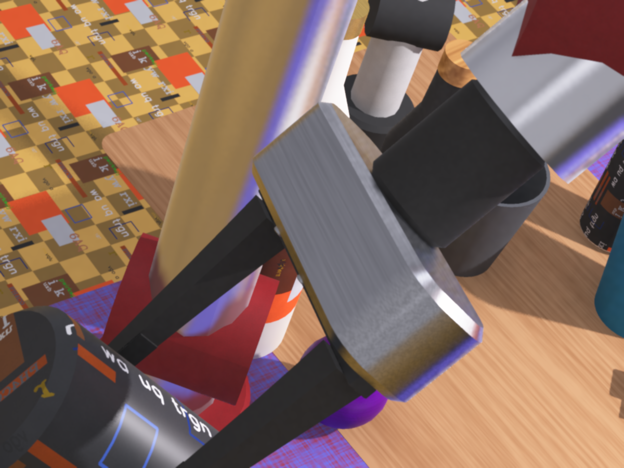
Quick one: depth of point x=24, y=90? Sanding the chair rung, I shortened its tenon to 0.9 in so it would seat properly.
91.6 in
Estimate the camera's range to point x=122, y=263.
85.3 in
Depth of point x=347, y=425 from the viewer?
48.9 in
